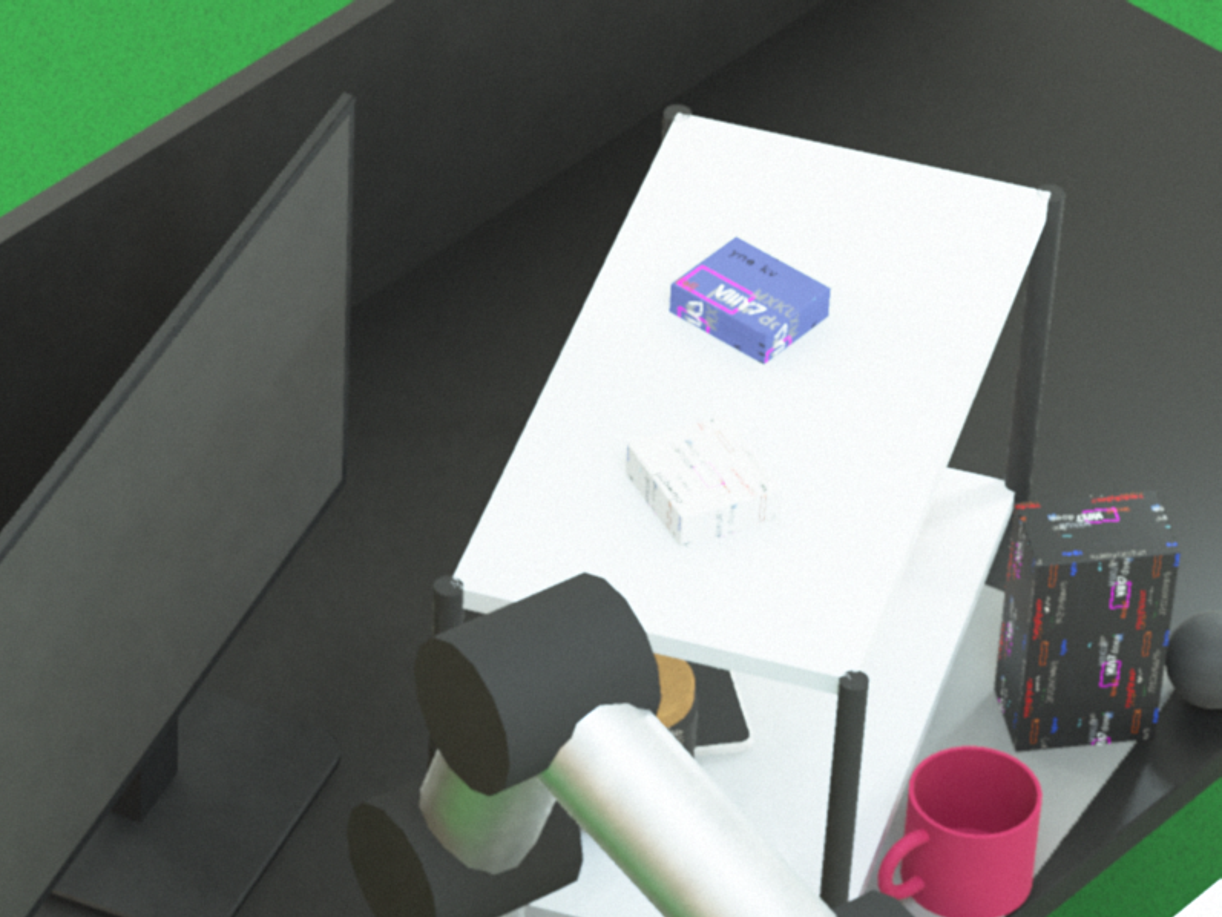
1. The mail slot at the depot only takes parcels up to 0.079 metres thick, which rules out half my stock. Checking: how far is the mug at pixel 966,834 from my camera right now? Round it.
It's roughly 4.1 metres from the lens.
